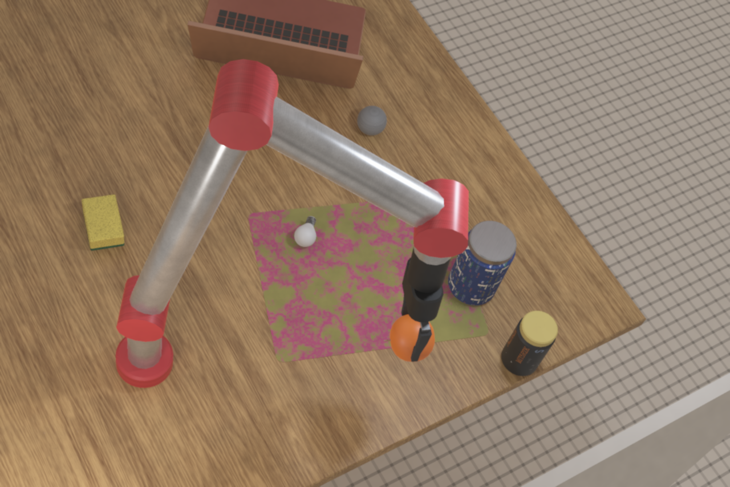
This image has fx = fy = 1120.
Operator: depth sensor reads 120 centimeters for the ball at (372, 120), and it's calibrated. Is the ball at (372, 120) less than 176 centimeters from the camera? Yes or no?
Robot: Yes
